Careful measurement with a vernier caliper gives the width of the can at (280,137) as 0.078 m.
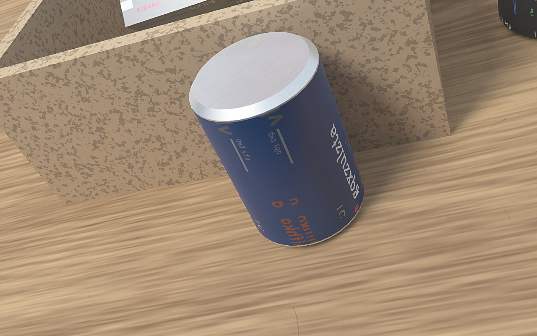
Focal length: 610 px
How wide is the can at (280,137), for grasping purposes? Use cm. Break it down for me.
Physical span = 7.8 cm, as given
Answer: 7.8 cm
